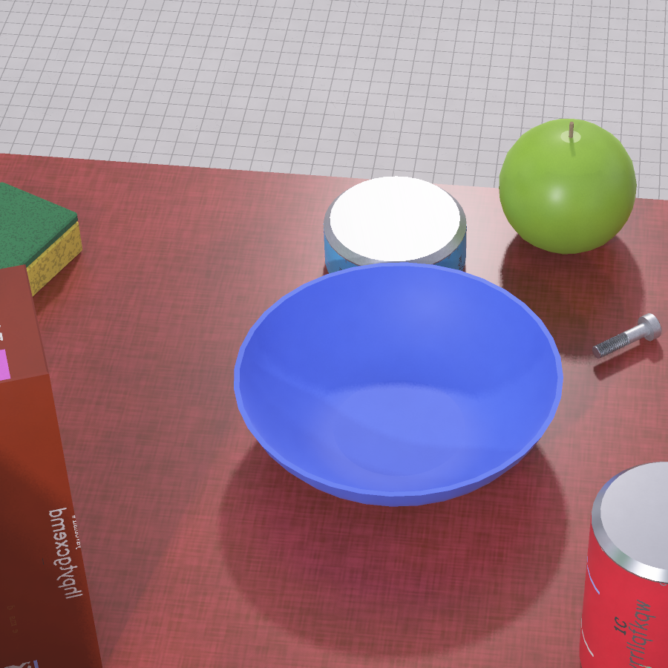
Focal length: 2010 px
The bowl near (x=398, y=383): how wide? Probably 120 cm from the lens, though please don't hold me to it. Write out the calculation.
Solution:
Distance ≈ 107.5 cm
Edges: (234, 389), (562, 379)
Apparent size = sqrt((562 - 234)^2 + (389 - 379)^2) = 328 px
True size = distance * apparent size / focal length = 107.5 * 328 / 2010 = 17.5 cm
